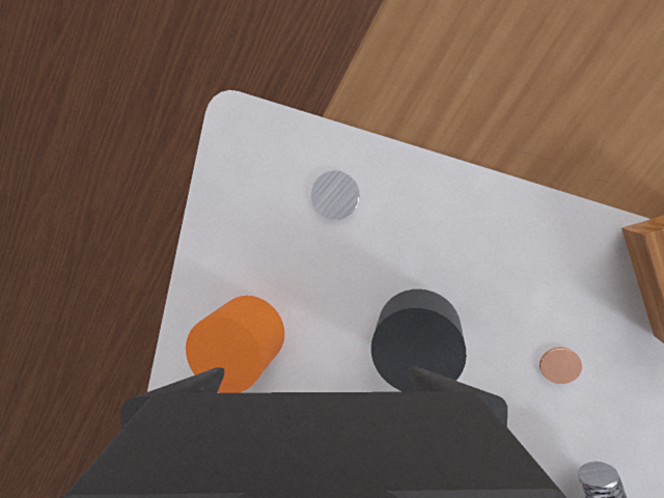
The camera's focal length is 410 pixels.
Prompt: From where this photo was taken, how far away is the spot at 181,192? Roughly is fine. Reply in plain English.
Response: About 115 cm from the camera.

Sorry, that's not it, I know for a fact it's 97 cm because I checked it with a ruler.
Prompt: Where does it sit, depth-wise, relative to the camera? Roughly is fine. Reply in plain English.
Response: 97 cm, as you mentioned.

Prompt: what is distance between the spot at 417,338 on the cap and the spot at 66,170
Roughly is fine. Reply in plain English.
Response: It comes to 115 cm.

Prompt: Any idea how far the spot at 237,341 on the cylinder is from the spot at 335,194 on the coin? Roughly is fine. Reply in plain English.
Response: It comes to 7 cm.

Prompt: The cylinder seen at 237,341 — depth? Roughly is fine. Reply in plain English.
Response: The camera is 17 cm from the cylinder seen at 237,341.

